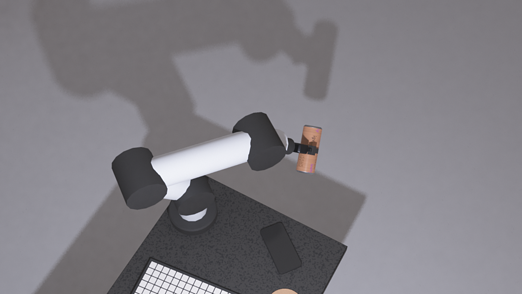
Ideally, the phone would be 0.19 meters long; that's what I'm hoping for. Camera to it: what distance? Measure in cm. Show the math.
True span ≈ 13.9 cm
Edge pixels: (270, 226), (291, 270)
Apparent span = √((291 − 270)² + (270 − 226)²) = 49 px
Focal length ≈ 710 px
Distance = focal length × true span ÷ apparent span = 710 × 13.9 ÷ 49 = 201.4 cm
